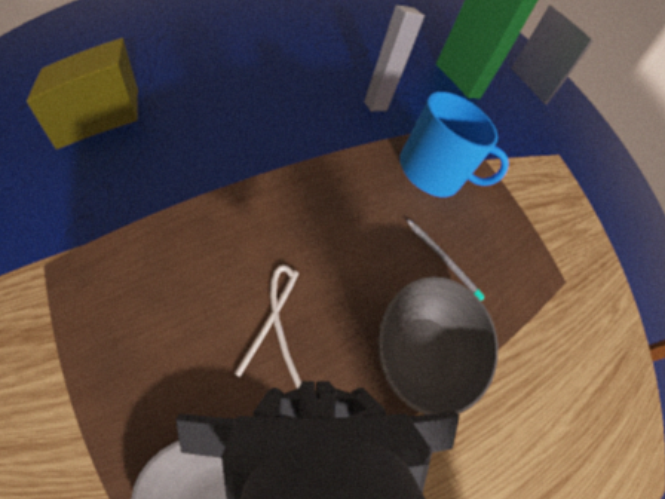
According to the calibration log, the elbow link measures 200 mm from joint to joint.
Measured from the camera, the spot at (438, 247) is 339 mm away.
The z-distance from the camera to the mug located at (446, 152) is 322 mm.
